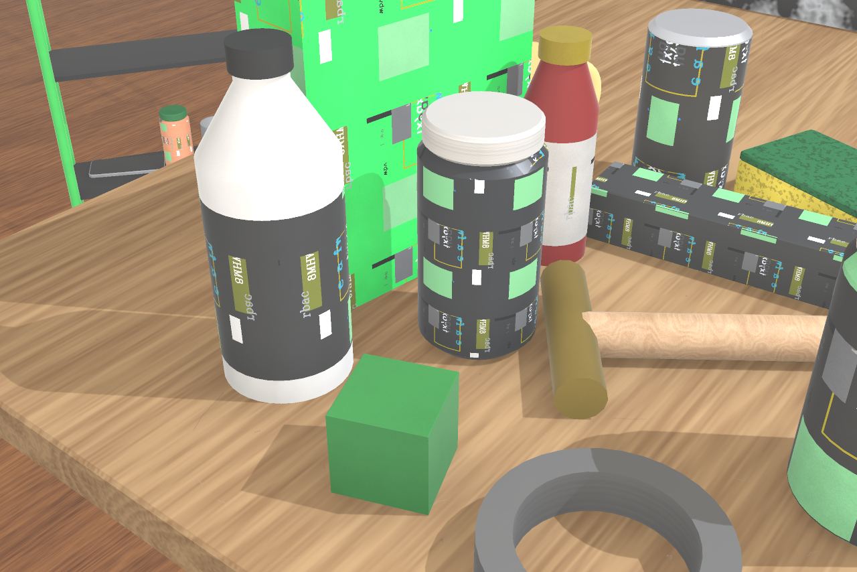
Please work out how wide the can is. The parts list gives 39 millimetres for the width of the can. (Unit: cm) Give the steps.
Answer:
Actual size = 3.9 cm (your figure)
No estimate is needed, so the answer is 3.9 cm.
